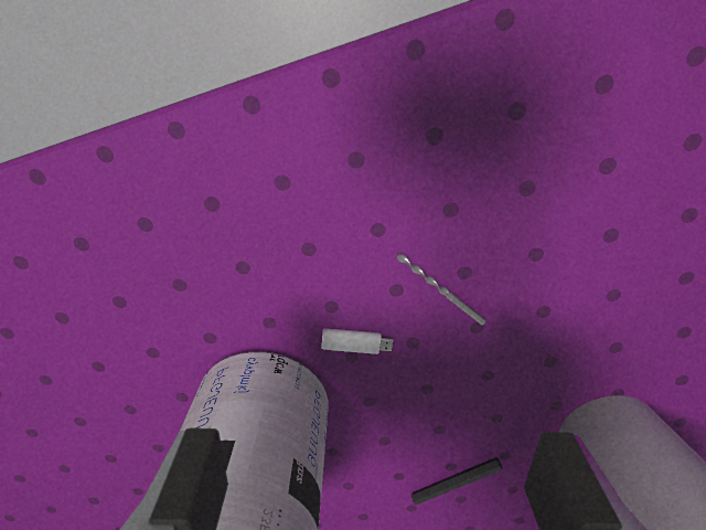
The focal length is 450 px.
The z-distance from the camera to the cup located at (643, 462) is 21.5 cm.
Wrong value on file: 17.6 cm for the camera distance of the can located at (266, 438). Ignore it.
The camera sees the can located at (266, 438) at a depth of 19.3 cm.
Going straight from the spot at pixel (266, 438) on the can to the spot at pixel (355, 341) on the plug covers 6.7 cm.
